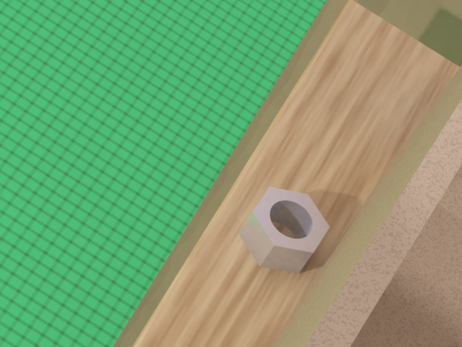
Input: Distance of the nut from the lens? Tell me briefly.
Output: 34.2 inches, roughly.
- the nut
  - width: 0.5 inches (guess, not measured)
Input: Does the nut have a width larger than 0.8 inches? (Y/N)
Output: Y
